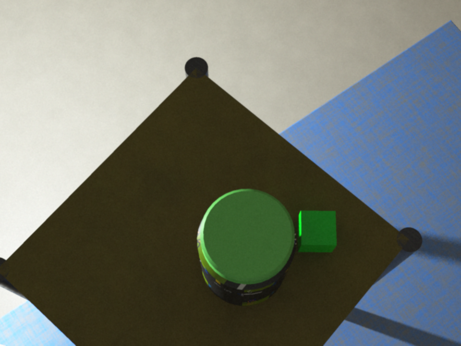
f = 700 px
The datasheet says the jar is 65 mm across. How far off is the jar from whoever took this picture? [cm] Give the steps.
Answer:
Actual size = 6.5 cm (as stated)
Opposite edges: (199, 256), (295, 237)
Size in pixels = √((295 - 199)² + (256 - 237)²) = 98 px
Depth = focal length · actual size / size in pixels = 700 · 6.5 / 98 = 46.4 cm
